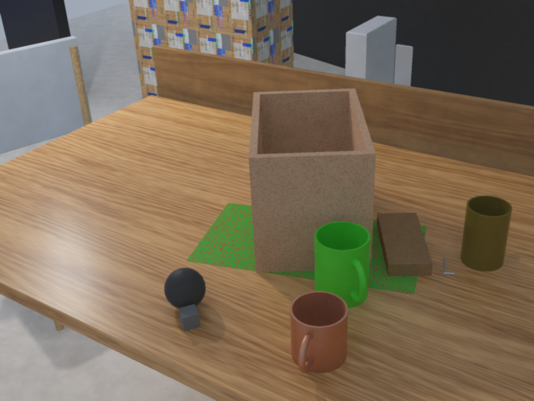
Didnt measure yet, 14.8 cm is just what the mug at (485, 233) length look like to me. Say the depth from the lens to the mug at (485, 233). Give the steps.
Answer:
Actual size ≈ 12.9 cm
Opposite edges: (479, 270), (491, 196)
Size in the image = √((491 - 479)² + (270 - 196)²) = 75 px
Focal length ≈ 660 px
Distance = focal length × actual size / size in the image = 660 × 12.9 / 75 = 113.5 cm
